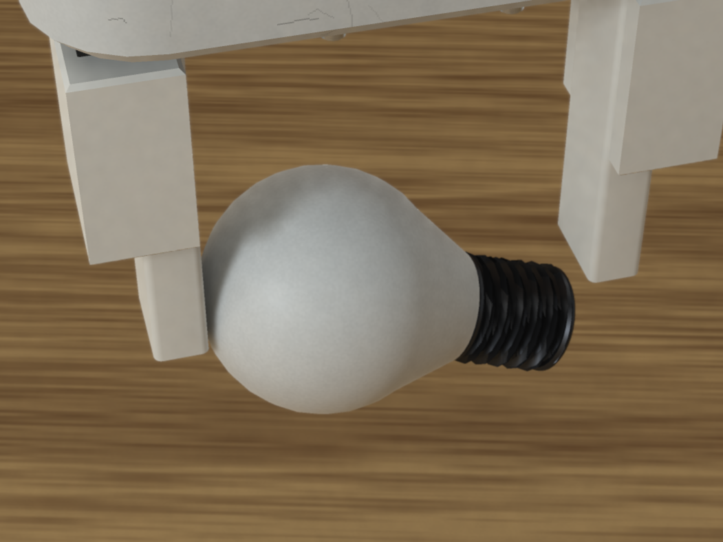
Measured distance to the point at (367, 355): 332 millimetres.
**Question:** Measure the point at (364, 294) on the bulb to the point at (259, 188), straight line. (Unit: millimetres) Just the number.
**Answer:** 33

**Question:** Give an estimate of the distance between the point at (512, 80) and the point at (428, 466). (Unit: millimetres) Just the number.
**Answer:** 235

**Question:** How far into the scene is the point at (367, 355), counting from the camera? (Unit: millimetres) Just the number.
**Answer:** 332

